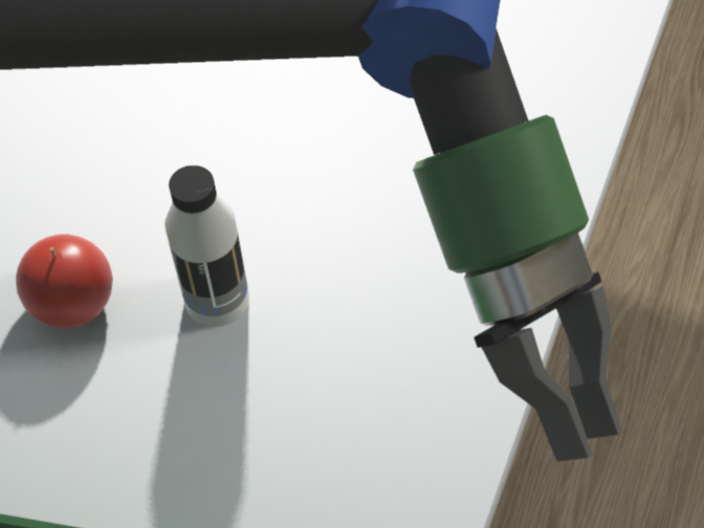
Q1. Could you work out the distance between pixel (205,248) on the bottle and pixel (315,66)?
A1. Looks like 27.7 centimetres.

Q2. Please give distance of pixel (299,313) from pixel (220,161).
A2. About 15.6 centimetres, straight-line.

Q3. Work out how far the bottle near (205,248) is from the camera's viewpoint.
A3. The camera is 87.7 centimetres from the bottle near (205,248).

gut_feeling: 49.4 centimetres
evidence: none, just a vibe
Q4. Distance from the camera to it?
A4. It's roughly 87.7 centimetres from the lens.

